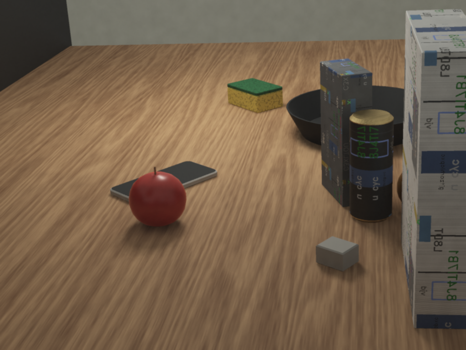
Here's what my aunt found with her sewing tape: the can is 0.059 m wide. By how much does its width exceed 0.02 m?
0.039 m
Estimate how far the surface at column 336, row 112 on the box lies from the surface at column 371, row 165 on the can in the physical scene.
0.107 m
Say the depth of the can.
1.137 m
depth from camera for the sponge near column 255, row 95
1.688 m
